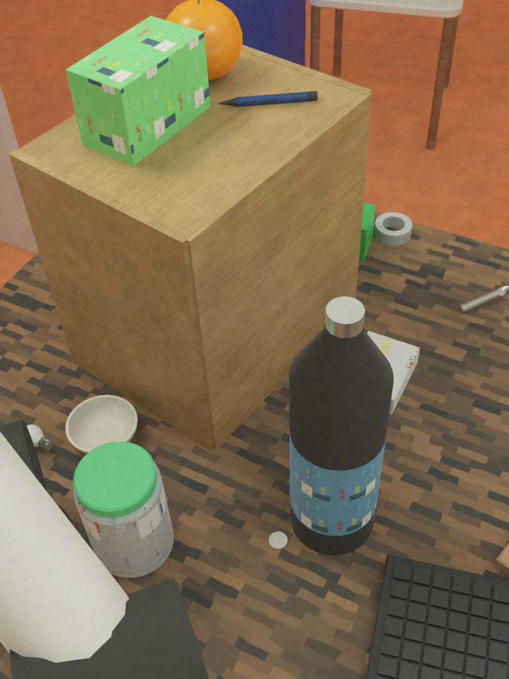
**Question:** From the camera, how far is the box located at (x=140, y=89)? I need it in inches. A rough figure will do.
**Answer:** 29 in

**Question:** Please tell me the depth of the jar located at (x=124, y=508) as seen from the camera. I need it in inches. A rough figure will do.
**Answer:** 28 in

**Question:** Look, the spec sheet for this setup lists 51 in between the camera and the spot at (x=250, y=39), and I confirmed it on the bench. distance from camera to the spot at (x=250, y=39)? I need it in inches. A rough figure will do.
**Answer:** 51 in

